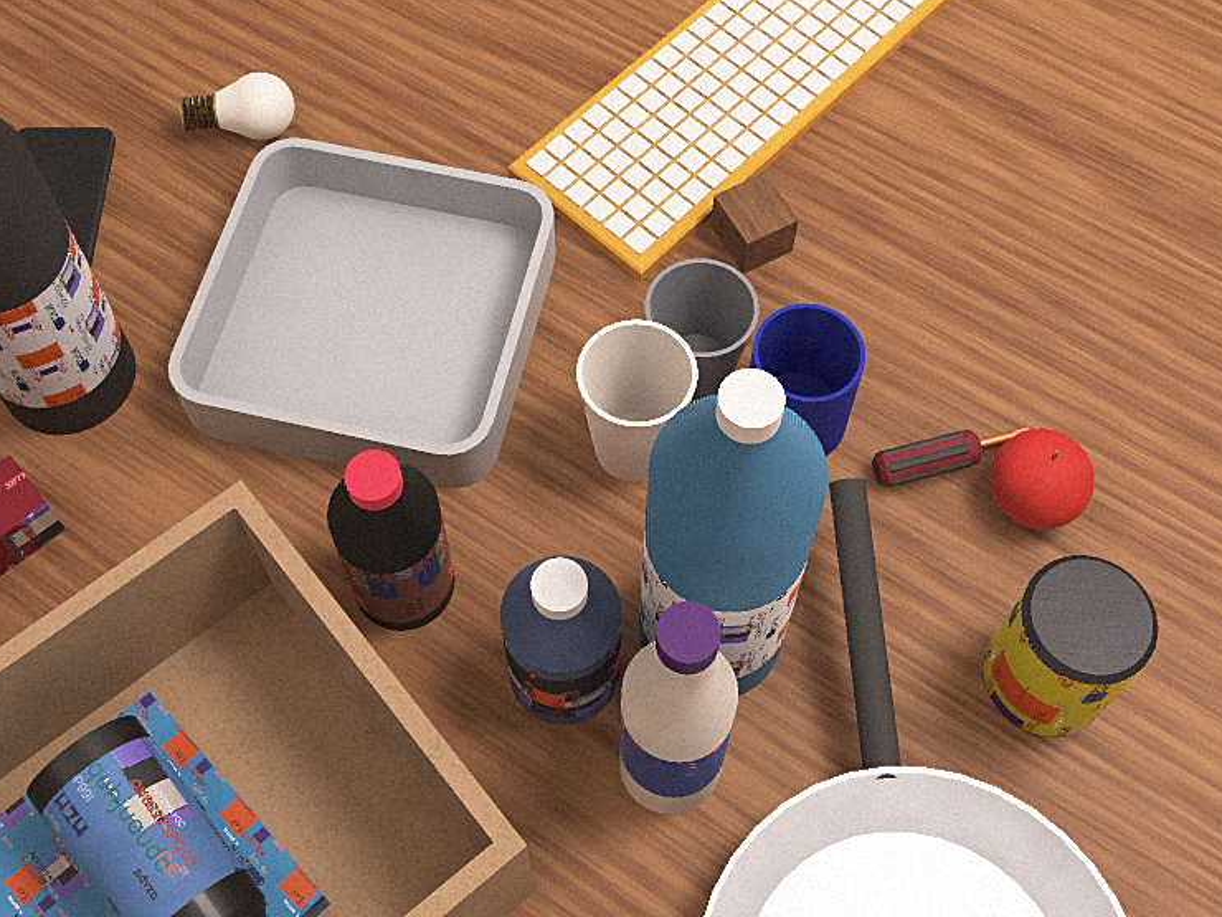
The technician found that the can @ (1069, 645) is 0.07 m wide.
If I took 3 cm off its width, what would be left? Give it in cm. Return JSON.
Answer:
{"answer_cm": 4}
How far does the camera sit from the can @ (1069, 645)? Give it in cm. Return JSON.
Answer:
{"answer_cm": 86.8}
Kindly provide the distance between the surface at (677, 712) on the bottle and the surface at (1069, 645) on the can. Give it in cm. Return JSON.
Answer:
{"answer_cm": 23}
